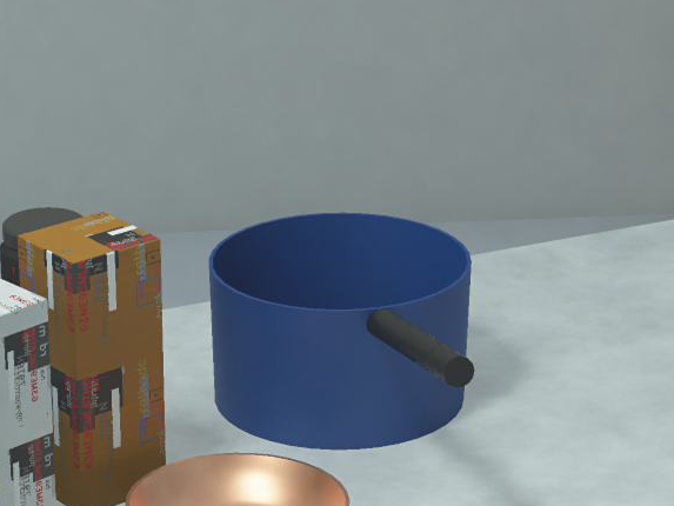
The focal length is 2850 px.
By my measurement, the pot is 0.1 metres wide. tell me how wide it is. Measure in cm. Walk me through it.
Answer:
Actual span ≈ 10.0 cm (given)
There's nothing to calculate: the width is 10.0 cm.
